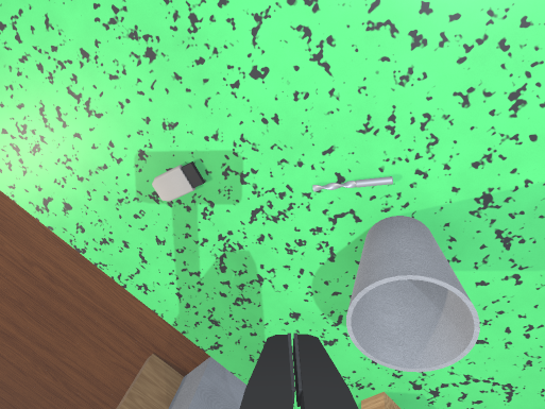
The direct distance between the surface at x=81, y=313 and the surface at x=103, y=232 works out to 1.34 m.
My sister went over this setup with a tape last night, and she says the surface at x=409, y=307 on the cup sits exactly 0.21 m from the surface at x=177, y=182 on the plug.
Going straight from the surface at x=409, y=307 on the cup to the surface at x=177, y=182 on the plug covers 0.21 m.
